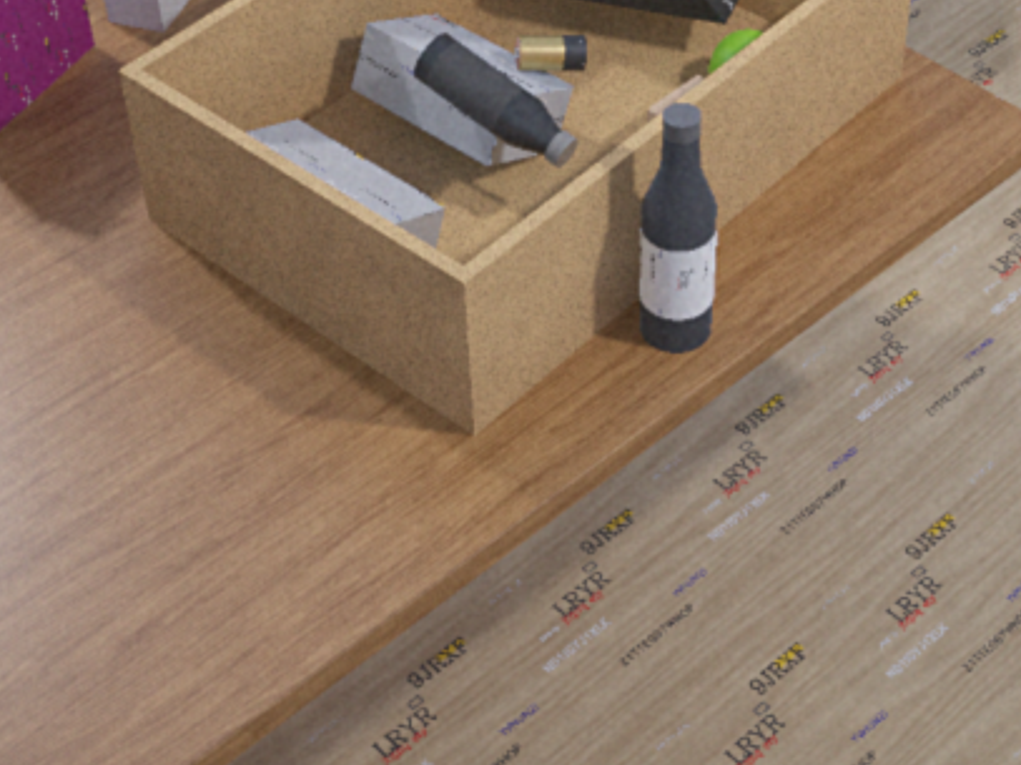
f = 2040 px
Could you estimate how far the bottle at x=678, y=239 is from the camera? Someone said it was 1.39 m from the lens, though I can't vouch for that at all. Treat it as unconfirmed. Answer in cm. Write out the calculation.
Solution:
Actual size ≈ 5.7 cm
Edge pixels: (643, 228), (716, 228)
Apparent size = 716 - 643 = 73 px
Depth = focal length · actual size / apparent size = 2040 · 5.7 / 73 = 159.3 cm
